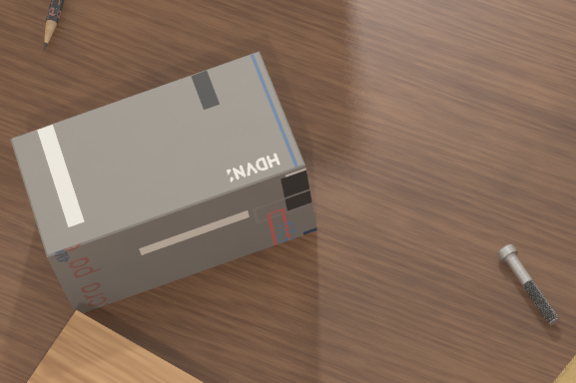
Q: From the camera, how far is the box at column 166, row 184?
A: Approx. 0.87 m
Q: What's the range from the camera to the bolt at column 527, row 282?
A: Approx. 0.893 m
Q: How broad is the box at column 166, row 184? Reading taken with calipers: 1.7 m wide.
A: About 0.128 m, going by the photo. Is 1.7 m a typo?
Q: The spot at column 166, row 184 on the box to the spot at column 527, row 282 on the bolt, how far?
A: Approx. 0.183 m
